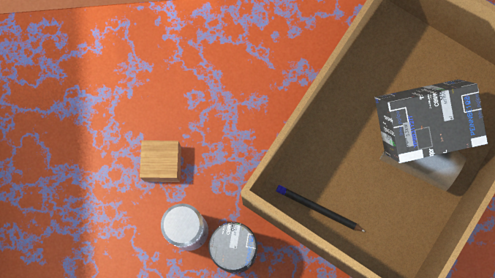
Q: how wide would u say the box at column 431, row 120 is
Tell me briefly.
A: 0.088 metres or so.
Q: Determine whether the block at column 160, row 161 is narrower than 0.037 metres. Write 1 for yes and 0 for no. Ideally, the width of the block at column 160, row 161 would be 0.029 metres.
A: 0.
